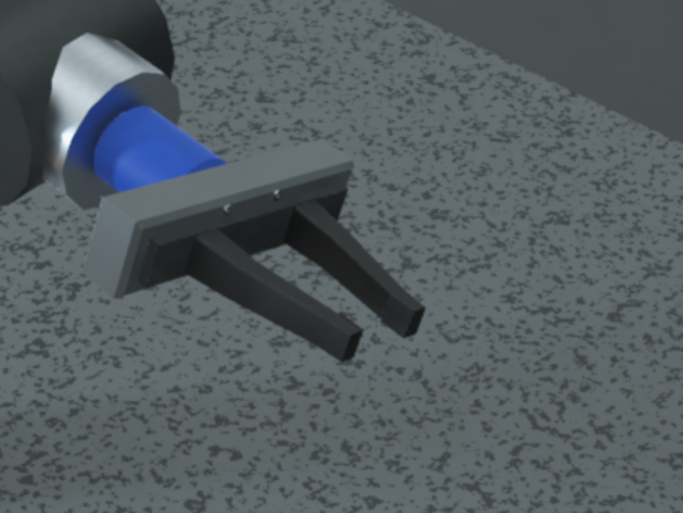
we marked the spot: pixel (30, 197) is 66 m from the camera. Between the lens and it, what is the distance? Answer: I think there's been a mix-up: it looks like 66 inches, not 66 m.
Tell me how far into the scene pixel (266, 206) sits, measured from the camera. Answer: 42.7 inches
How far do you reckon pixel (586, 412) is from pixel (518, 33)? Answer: 77 inches
